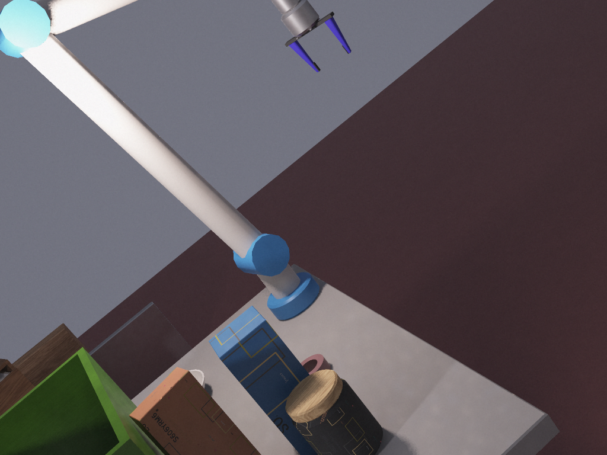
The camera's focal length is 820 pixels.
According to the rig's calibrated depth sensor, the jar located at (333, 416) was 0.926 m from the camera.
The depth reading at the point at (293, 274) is 1.42 m.
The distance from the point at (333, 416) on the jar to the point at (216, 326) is 3.233 m.
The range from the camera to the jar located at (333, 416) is 0.926 m.
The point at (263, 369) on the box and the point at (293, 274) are 0.443 m apart.
